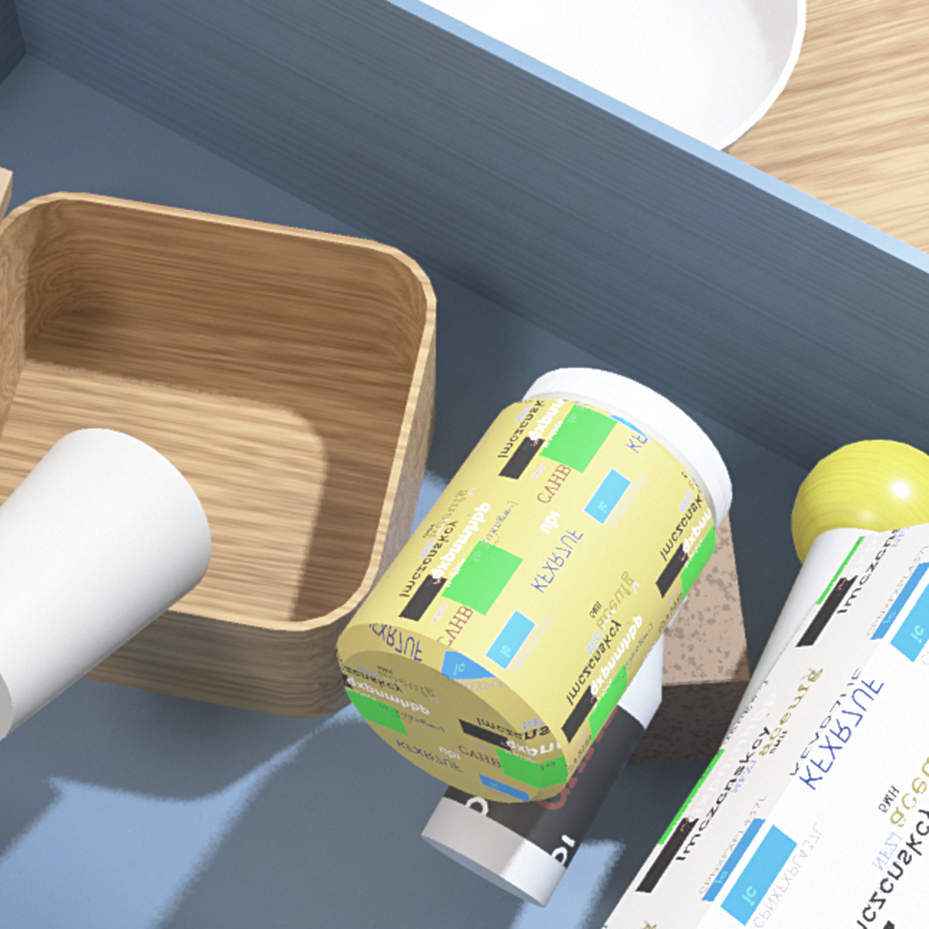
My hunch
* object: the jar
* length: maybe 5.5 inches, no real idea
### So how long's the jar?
Estimated 5.6 inches.

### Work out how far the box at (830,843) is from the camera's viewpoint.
Roughly 26.9 inches from the viewpoint.

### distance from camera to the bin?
Maybe 38.6 inches.

